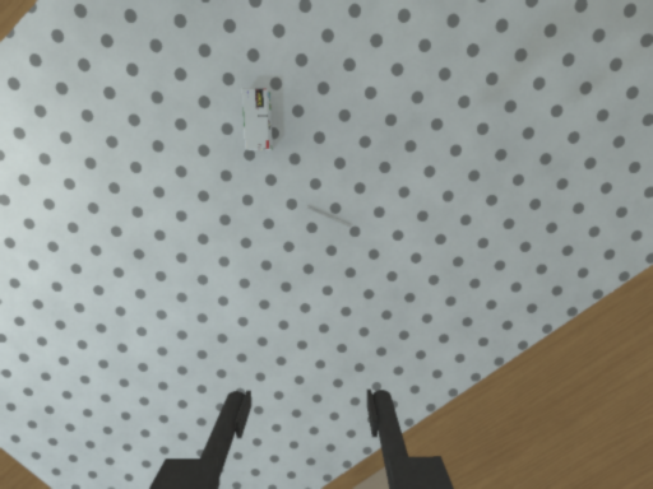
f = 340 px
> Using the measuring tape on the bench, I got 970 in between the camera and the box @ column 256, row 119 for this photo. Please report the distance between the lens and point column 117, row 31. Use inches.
14.4 in.
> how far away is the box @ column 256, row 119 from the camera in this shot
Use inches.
Roughly 14.3 in. The 970 in figure must have the wrong number or unit.
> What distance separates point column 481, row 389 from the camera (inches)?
53.5 in.
